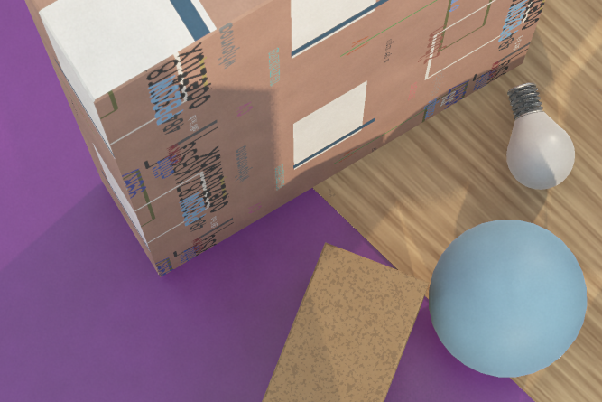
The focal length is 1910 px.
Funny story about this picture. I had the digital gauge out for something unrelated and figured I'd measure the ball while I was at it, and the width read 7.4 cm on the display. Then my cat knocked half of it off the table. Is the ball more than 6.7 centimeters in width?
Yes.

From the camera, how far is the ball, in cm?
88.4 centimeters.

